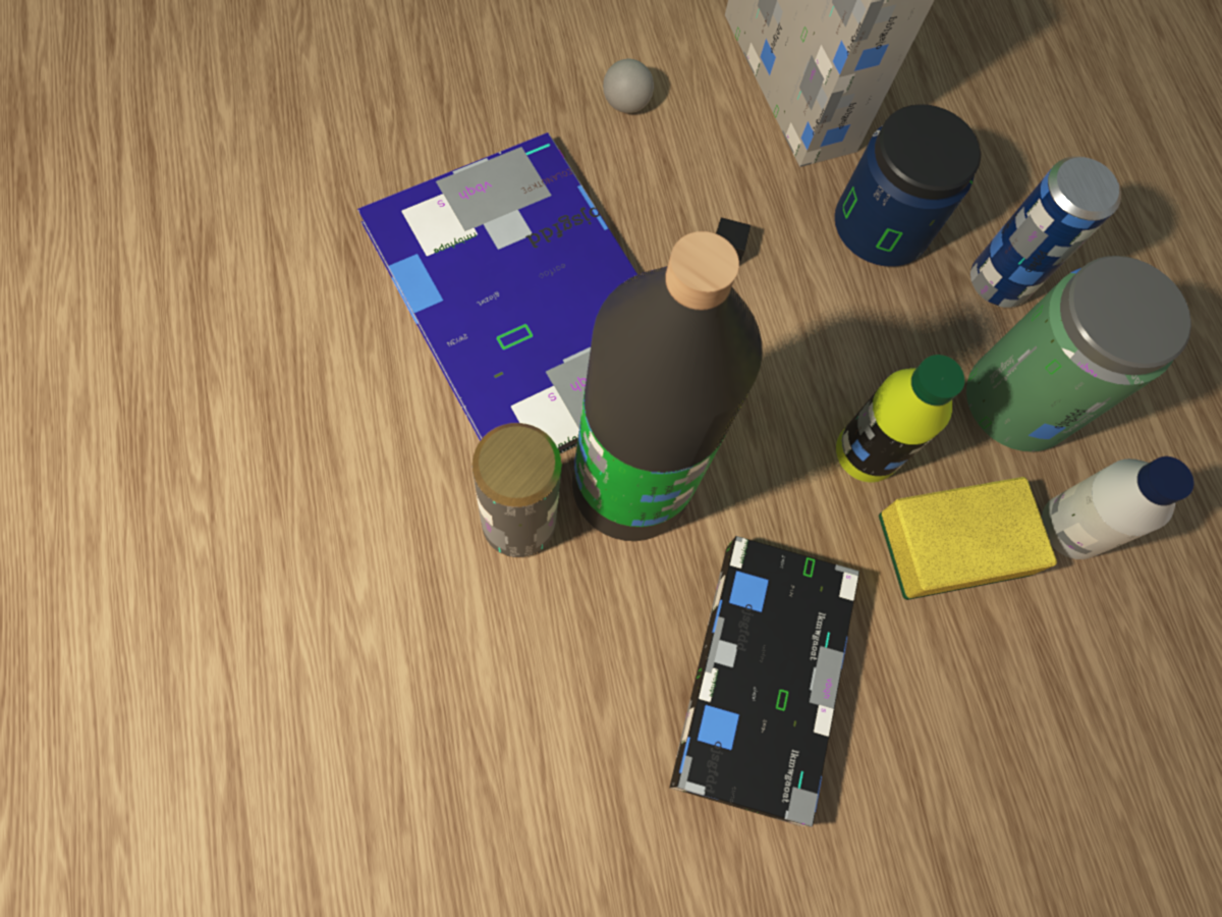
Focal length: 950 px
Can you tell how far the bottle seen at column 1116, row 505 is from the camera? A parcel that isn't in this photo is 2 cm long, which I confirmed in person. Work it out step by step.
True size: about 11.5 cm
Endpoints: (1046, 534), (1191, 472)
Size in pixels = sqrt((1191 - 1046)^2 + (534 - 472)^2) = 158 px
Depth = focal length * true size / size in pixels = 950 * 11.5 / 158 = 69.1 cm
